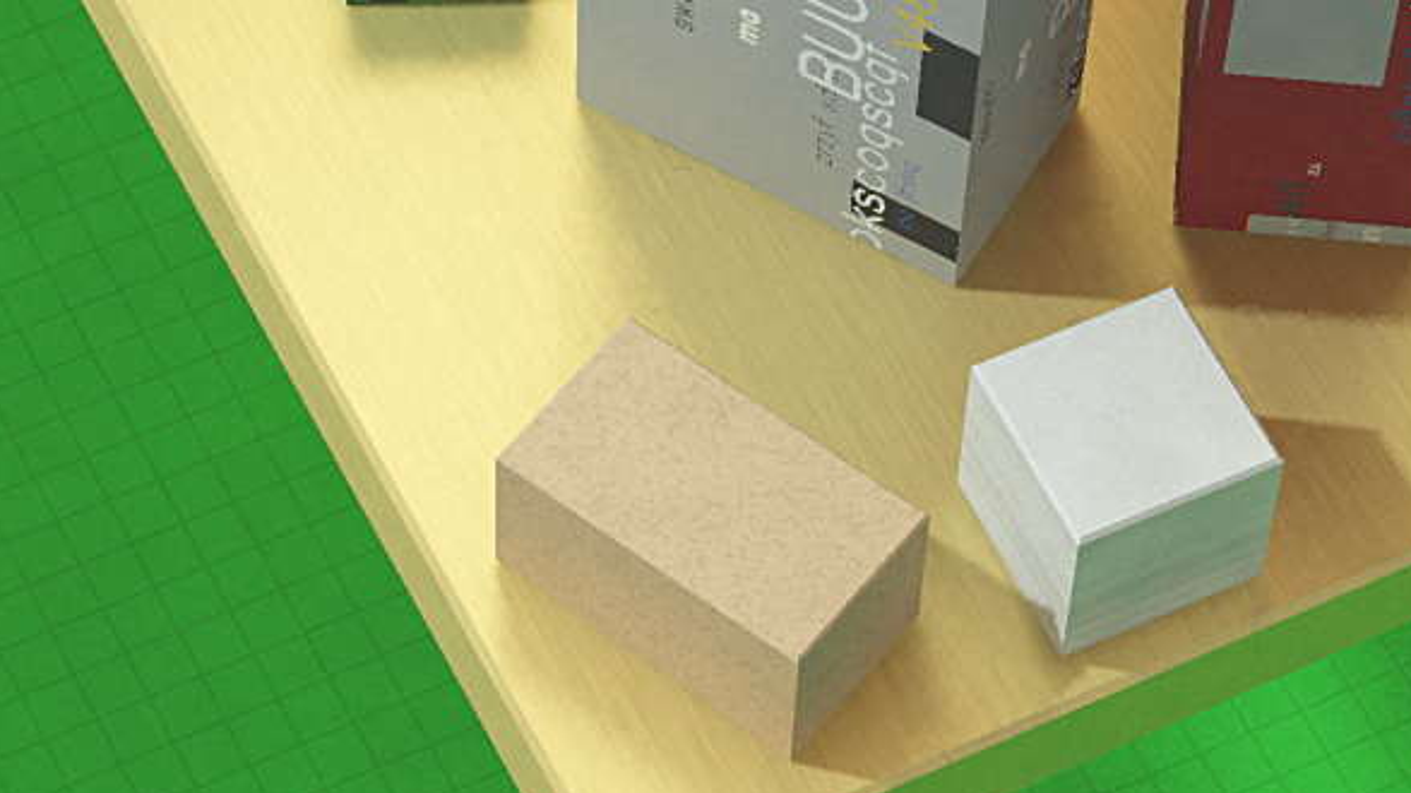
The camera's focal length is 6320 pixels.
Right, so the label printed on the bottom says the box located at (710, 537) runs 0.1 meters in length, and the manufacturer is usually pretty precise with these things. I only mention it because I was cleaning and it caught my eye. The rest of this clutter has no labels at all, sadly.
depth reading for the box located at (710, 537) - 1.47 meters
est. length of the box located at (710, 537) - 0.1 meters
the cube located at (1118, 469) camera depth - 1.47 meters
